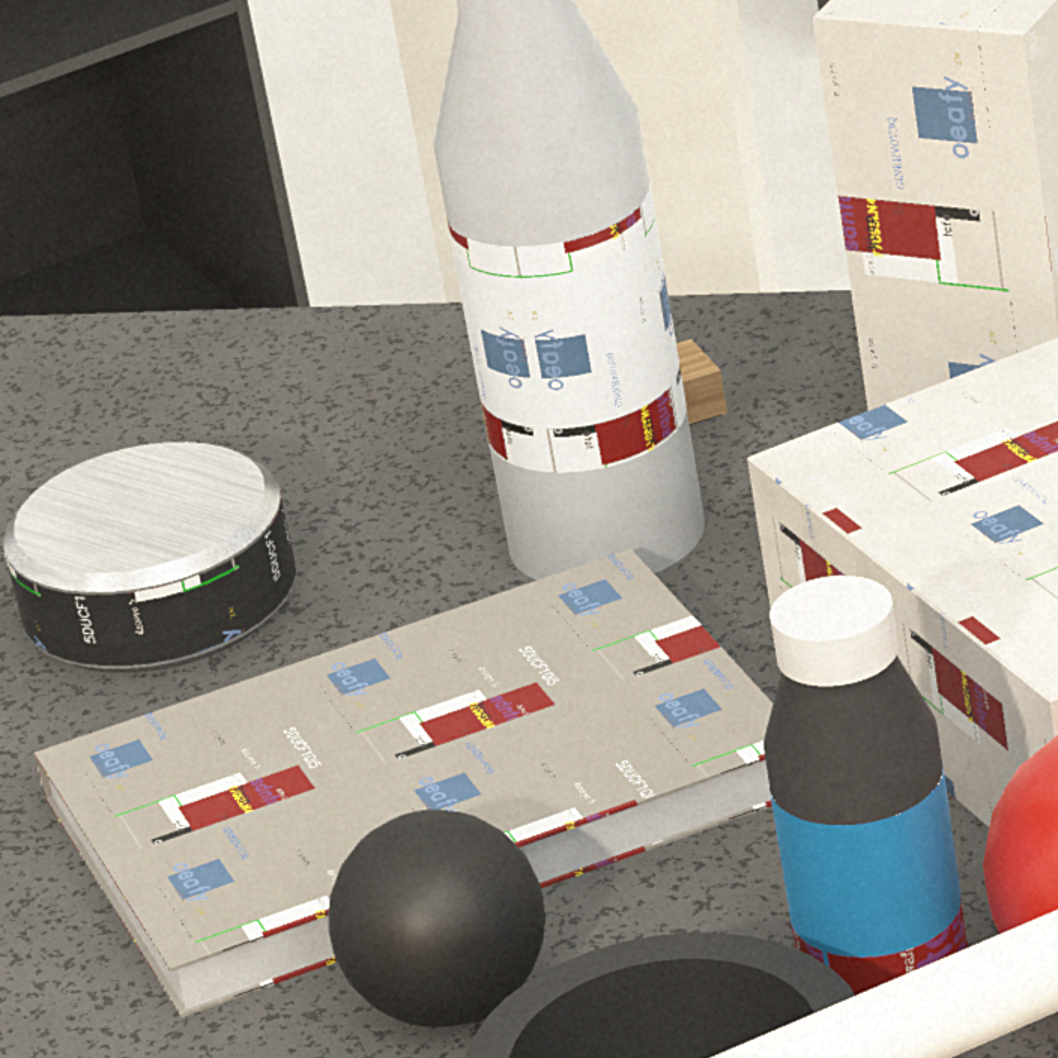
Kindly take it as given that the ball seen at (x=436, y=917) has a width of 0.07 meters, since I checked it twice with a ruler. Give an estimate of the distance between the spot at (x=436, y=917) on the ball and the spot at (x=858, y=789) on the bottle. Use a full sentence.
The direct distance between the spot at (x=436, y=917) on the ball and the spot at (x=858, y=789) on the bottle works out to 0.15 meters.
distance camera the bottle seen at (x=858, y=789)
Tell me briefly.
The depth of the bottle seen at (x=858, y=789) is 1.53 meters.
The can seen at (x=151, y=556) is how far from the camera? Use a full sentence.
The distance between the lens and the can seen at (x=151, y=556) is 1.85 meters.
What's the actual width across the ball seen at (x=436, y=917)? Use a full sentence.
The width across the ball seen at (x=436, y=917) works out to 0.07 meters.
